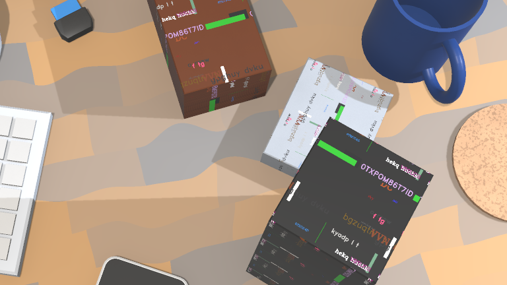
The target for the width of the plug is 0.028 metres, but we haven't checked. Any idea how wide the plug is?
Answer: 0.029 metres
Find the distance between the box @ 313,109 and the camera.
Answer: 0.684 metres
